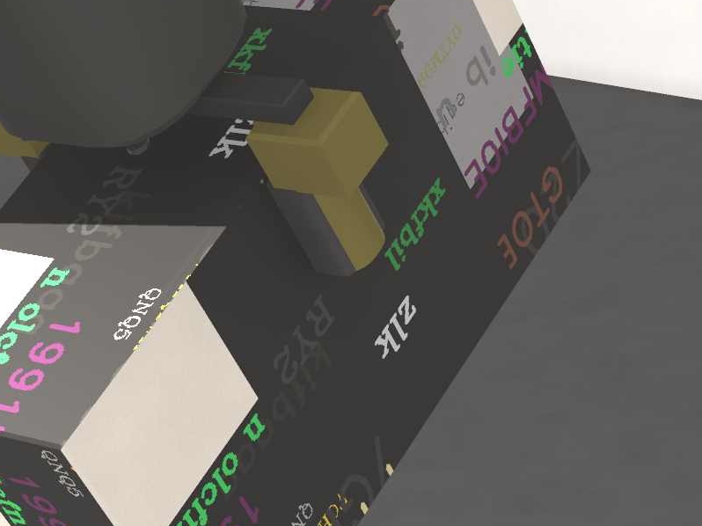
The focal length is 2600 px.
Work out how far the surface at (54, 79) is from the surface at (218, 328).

Around 6.5 cm.

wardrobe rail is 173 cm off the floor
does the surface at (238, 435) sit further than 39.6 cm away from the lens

Yes

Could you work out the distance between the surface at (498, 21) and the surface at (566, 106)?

332.2 cm or so.

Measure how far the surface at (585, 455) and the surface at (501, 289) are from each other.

Roughly 207.9 cm.

